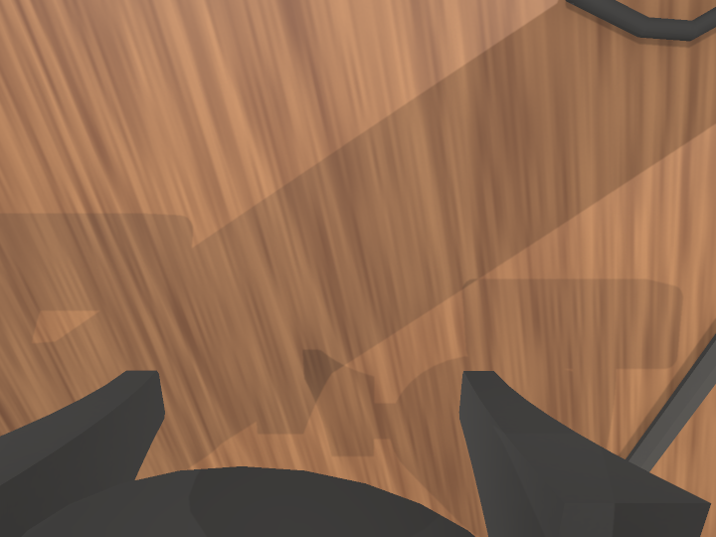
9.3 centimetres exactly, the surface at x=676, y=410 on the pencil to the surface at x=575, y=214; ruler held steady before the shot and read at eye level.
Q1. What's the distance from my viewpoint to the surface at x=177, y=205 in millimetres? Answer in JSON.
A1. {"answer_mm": 163}

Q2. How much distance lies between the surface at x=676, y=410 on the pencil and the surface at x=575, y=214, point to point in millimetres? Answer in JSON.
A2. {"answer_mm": 93}

